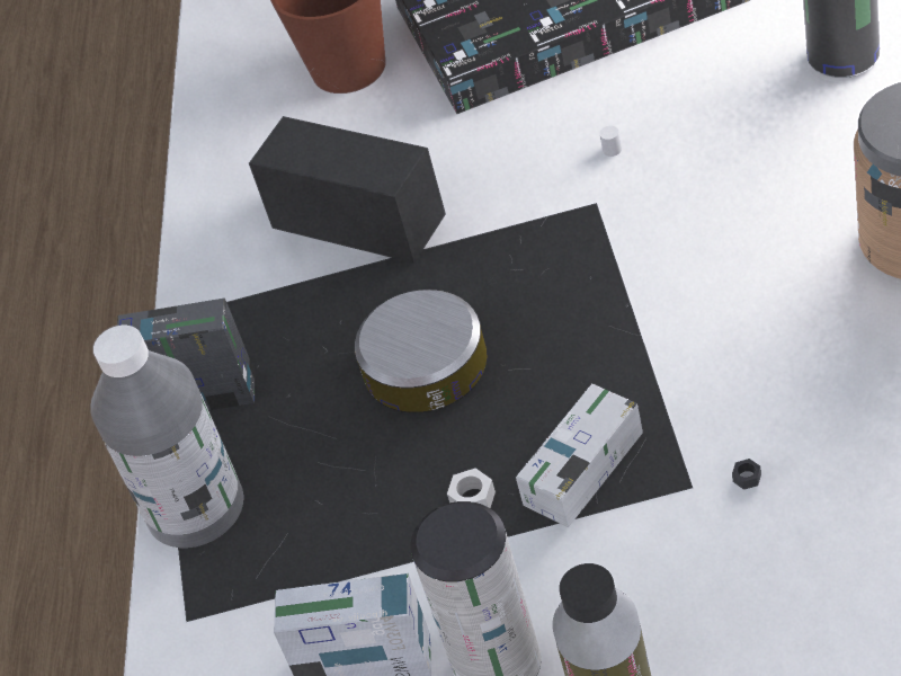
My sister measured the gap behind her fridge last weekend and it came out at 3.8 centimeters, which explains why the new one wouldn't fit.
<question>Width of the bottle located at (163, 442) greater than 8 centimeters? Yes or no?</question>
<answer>No</answer>
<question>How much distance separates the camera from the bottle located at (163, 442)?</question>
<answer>I'd estimate 123.2 centimeters.</answer>
